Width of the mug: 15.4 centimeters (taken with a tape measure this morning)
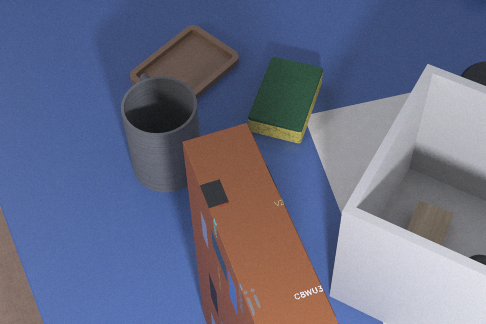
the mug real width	15.4 centimeters
